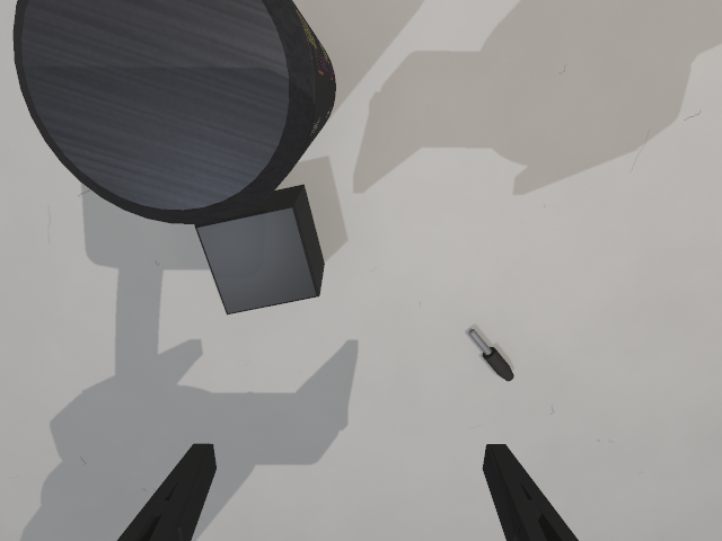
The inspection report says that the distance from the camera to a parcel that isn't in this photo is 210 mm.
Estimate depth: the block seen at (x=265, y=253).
The distance between the lens and the block seen at (x=265, y=253) is 187 mm.
